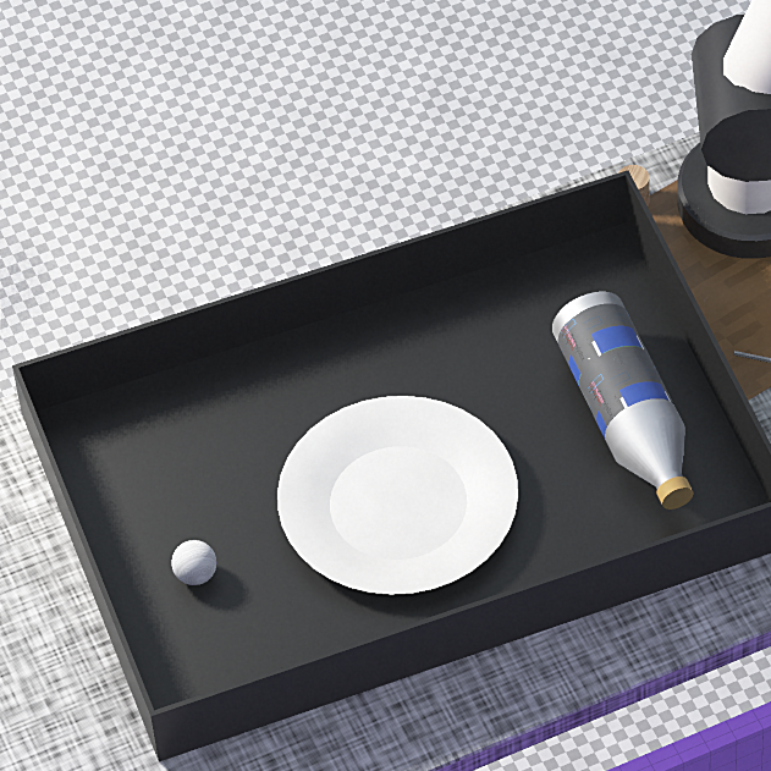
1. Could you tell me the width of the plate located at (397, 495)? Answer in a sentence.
It's about 0.22 m across.
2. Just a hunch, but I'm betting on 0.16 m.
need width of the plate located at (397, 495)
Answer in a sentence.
My estimate is 0.22 m.
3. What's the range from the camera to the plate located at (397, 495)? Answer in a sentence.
I'd estimate 3.88 m.
